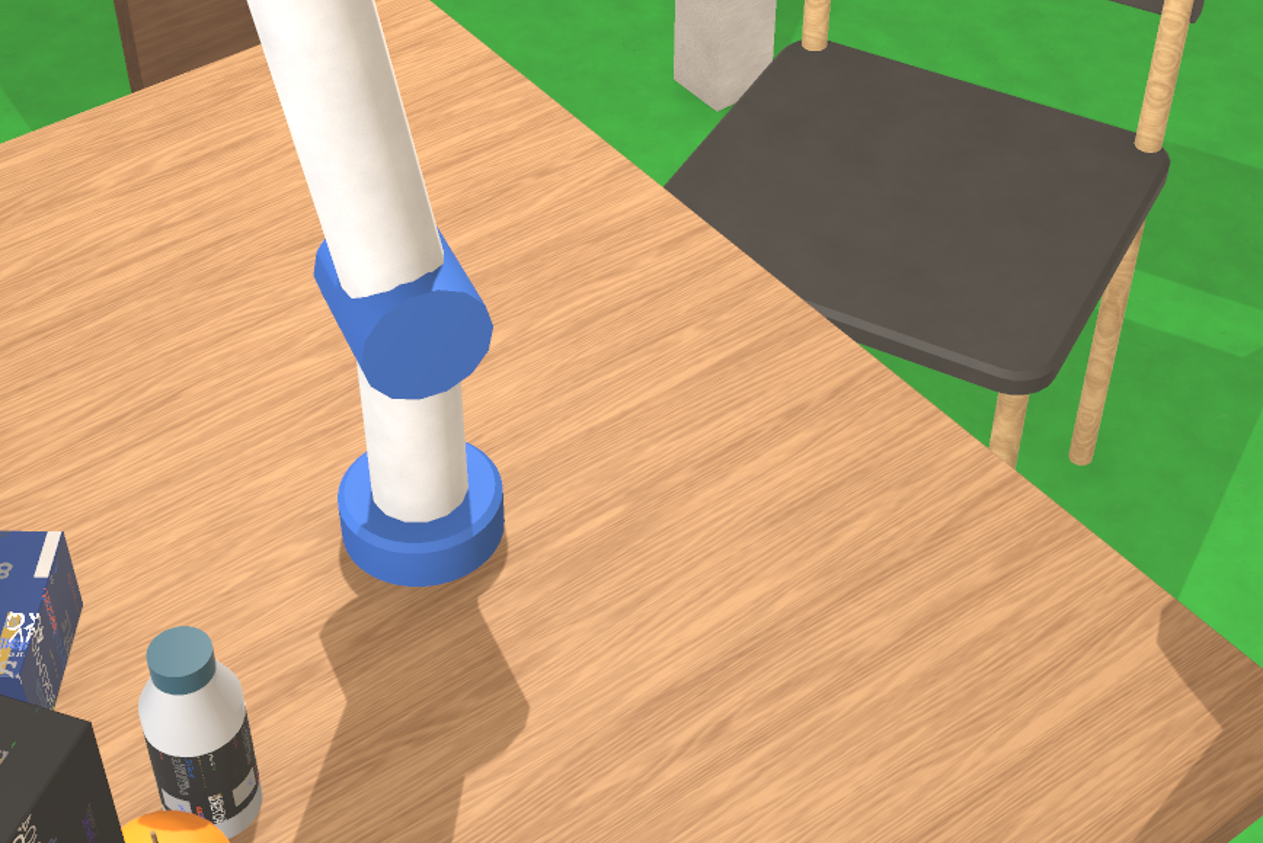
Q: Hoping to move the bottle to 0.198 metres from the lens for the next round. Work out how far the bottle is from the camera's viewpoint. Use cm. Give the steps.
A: True size ≈ 4.7 cm
Edges: (146, 743), (247, 723)
Size in pixels = √((247 - 146)² + (743 - 723)²) = 103 px
Focal length ≈ 2030 px
Depth = focal length · true size / size in pixels = 2030 · 4.7 / 103 = 92.6 cm
